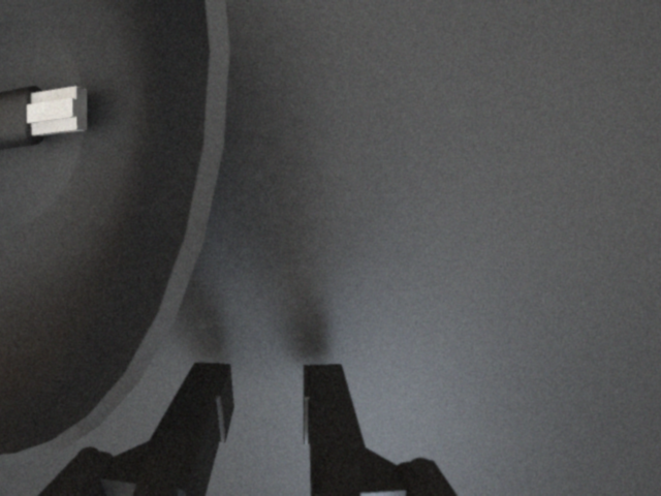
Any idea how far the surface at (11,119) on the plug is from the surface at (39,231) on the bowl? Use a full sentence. As the crow flies, the surface at (11,119) on the plug to the surface at (39,231) on the bowl is 3.5 centimetres.
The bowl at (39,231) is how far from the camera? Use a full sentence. The bowl at (39,231) sits 11 centimetres from the camera.
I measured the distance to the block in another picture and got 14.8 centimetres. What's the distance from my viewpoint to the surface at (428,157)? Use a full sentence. Relative to the camera, the surface at (428,157) sits at a depth of 11.9 centimetres.
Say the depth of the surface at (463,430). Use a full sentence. The surface at (463,430) has a depth from the camera of 14.1 centimetres.
